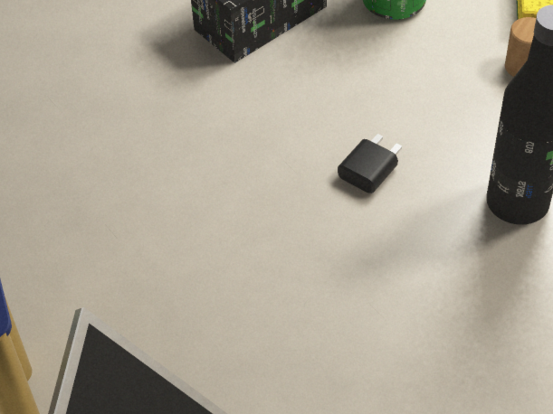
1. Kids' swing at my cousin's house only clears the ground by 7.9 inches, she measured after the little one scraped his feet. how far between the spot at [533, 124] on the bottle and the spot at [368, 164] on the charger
7.3 inches
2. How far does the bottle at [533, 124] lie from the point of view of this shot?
The bottle at [533, 124] sits about 39.4 inches away.
